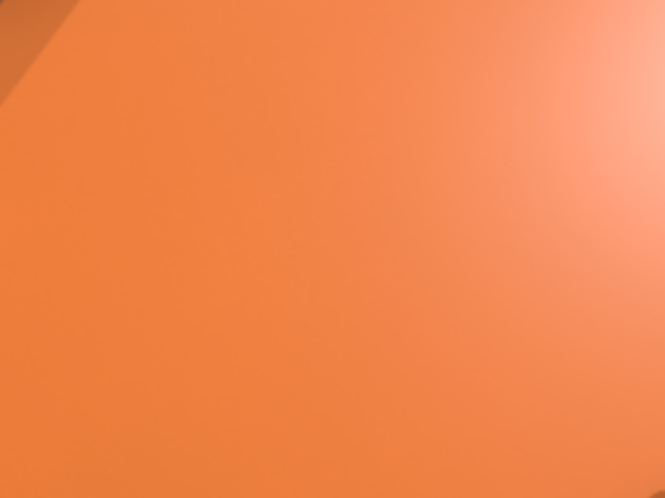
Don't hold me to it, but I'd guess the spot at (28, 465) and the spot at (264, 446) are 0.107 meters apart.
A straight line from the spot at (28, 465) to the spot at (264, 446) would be 0.028 meters long.
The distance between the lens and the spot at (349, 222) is 0.121 meters.
